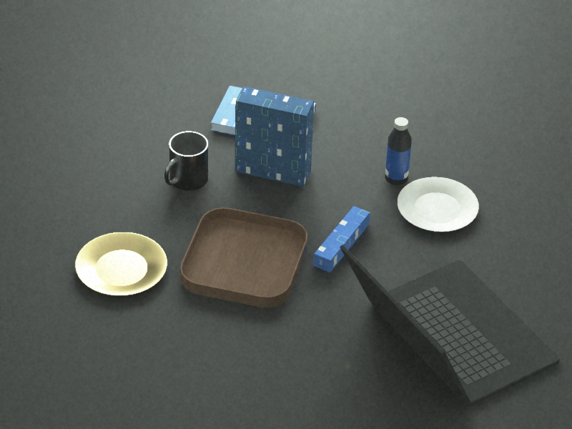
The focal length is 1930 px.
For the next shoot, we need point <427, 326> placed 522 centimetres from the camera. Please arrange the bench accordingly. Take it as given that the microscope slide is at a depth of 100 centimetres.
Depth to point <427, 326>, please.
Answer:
Point <427, 326> sits 400 centimetres from the camera.
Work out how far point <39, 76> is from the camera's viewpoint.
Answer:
The z-distance from the camera to point <39, 76> is 460 centimetres.
